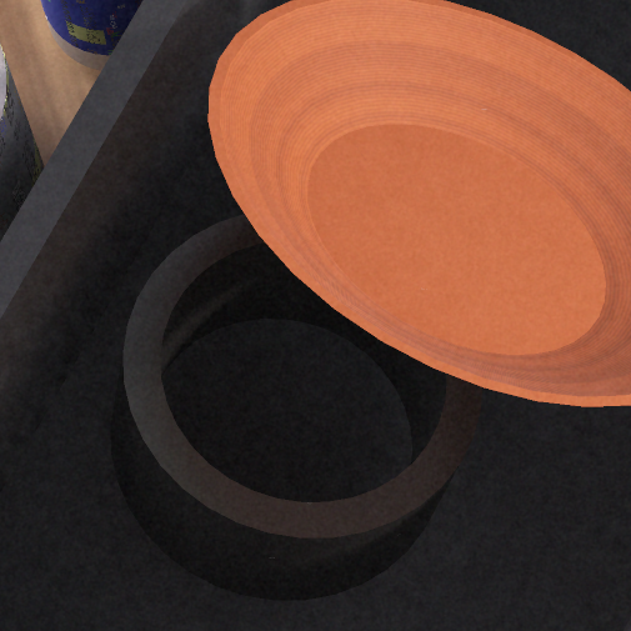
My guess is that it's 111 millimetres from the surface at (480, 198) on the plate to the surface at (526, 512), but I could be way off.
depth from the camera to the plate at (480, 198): 565 millimetres
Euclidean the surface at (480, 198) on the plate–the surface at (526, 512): 122 millimetres
